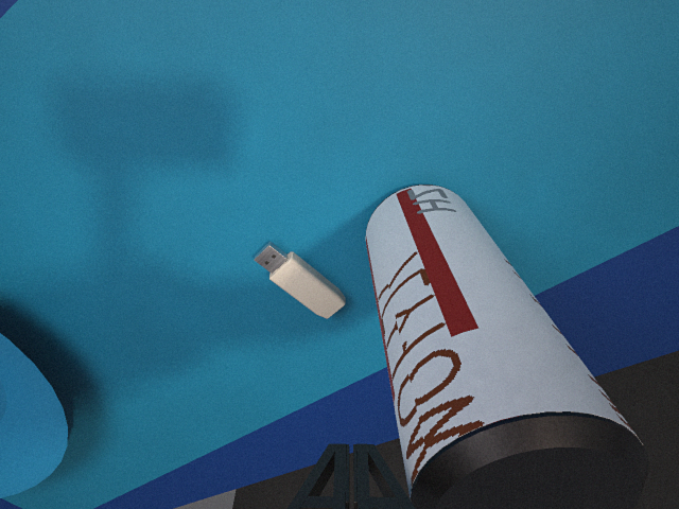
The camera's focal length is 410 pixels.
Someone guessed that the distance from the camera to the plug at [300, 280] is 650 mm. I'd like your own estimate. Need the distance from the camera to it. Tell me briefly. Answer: Around 207 mm.
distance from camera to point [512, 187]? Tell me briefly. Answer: 195 mm.
